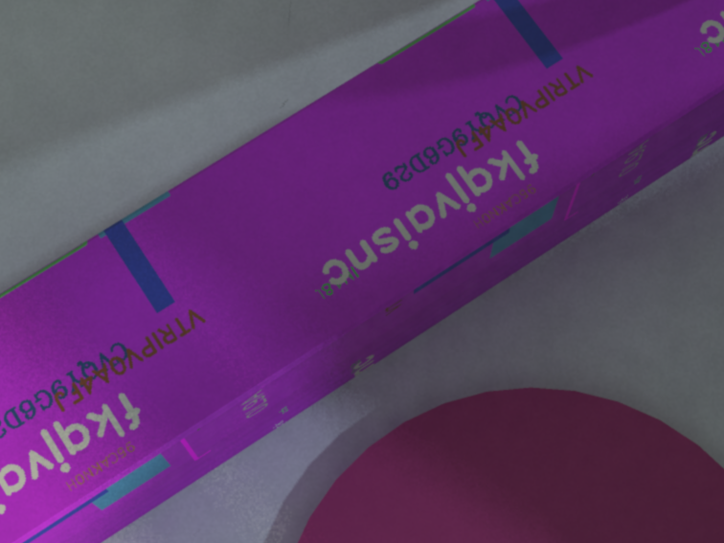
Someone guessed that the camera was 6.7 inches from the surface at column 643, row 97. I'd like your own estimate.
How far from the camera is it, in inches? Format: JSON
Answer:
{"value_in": 11}
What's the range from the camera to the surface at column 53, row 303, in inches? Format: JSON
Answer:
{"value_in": 10.6}
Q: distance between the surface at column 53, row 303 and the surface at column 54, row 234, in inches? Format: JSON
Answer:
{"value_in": 1.9}
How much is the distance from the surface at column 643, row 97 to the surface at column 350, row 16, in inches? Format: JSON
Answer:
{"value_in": 3.1}
